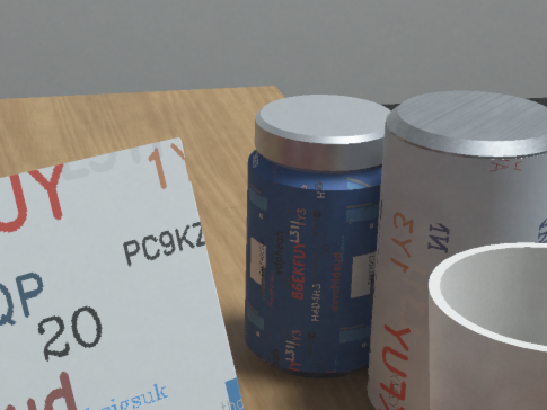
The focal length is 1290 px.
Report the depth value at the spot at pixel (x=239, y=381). It's roughly 528 millimetres from the lens.
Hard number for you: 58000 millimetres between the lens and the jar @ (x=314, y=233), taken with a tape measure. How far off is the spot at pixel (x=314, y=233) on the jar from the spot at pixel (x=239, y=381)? 73 millimetres
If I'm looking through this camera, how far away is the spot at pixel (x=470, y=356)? It's 331 millimetres away.
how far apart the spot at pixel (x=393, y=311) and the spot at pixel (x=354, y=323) Around 43 millimetres, point to point.
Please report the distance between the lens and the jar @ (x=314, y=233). I think there's been a mix-up: it looks like 501 millimetres, not 58000 millimetres.
